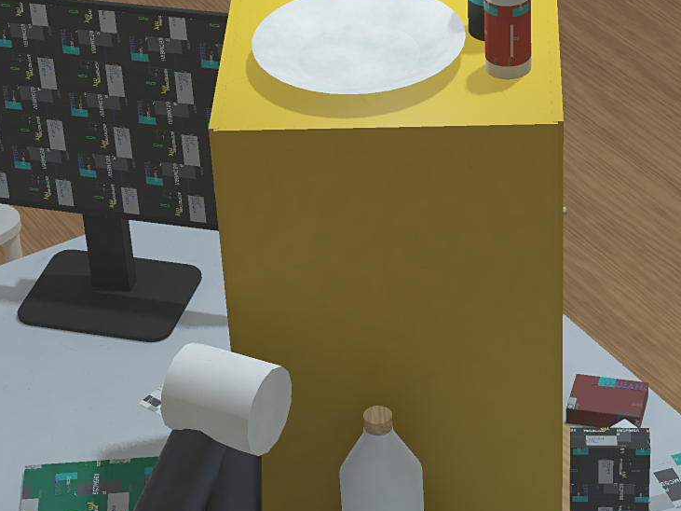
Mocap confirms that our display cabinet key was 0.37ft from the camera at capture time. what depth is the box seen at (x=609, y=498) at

Around 9ft

